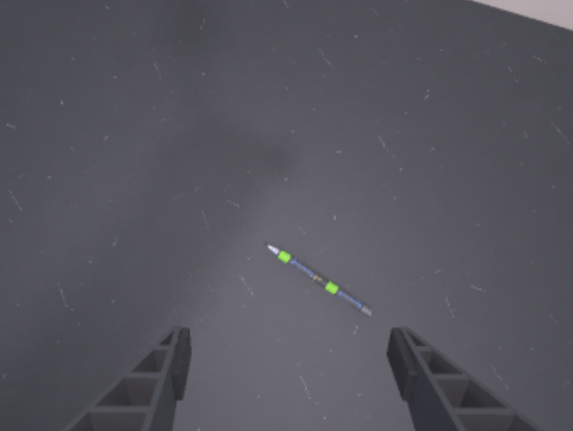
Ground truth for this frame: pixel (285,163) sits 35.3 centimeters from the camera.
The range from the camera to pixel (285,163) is 35.3 centimeters.
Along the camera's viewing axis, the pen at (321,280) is 33.6 centimeters out.
